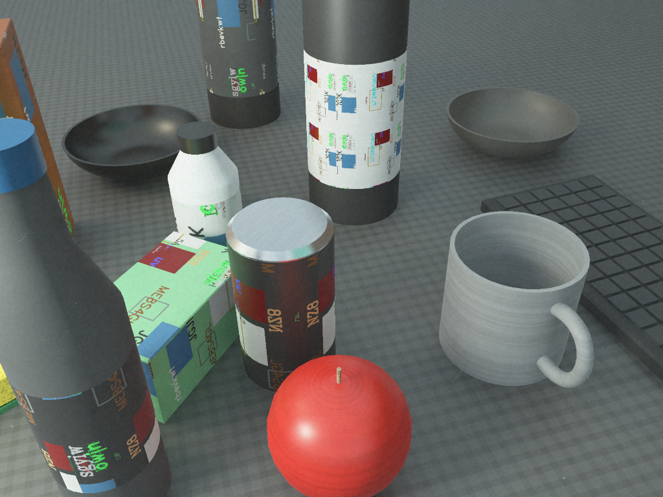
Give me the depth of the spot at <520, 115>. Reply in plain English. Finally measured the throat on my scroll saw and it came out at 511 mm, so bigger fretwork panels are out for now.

The spot at <520, 115> is at a depth of 754 mm.

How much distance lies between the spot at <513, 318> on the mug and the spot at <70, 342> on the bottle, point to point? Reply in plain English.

From the spot at <513, 318> on the mug to the spot at <70, 342> on the bottle it is 261 mm.

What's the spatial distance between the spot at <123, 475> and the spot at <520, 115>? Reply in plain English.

The straight-line distance between the spot at <123, 475> and the spot at <520, 115> is 605 mm.

